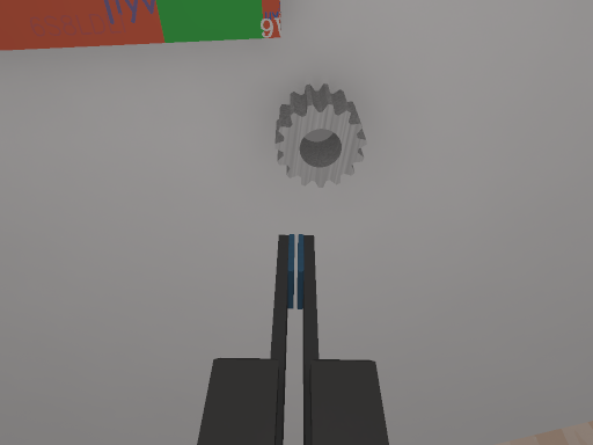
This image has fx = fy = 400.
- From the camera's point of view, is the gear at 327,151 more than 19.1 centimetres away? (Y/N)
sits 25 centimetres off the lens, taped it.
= Y
